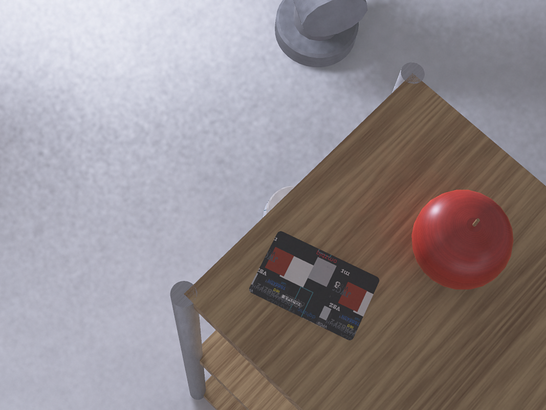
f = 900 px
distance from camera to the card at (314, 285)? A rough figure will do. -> 68 centimeters
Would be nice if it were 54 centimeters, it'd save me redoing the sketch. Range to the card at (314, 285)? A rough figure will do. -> 68 centimeters
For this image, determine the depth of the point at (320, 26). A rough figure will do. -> 119 centimeters
